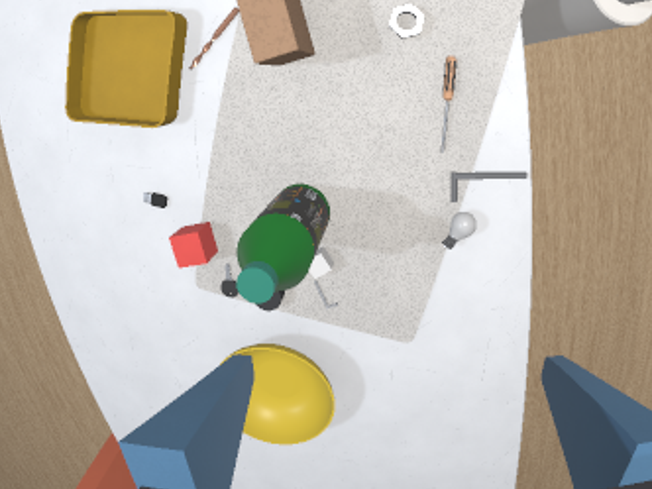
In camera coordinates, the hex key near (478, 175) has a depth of 18.8 inches.
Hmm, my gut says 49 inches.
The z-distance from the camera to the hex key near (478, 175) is 18.8 inches.
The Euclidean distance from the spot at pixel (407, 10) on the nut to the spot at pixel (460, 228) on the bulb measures 9.3 inches.
